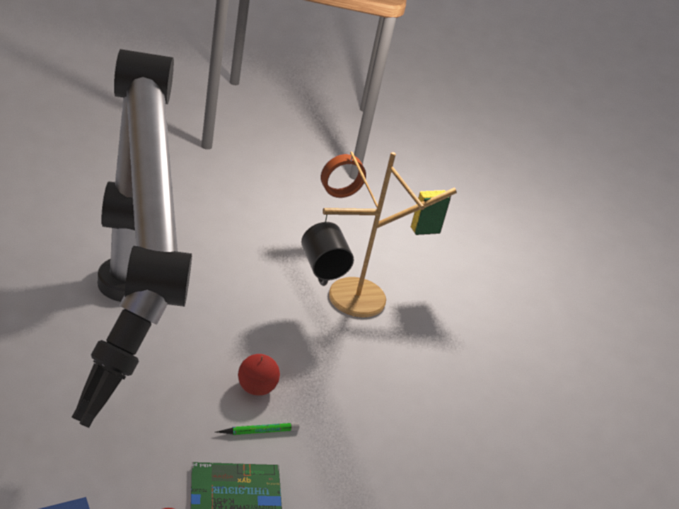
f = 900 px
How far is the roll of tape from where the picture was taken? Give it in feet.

6.1

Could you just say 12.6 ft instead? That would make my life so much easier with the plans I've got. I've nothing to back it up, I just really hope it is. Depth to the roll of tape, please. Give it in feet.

6.1

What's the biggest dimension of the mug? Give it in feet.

0.4

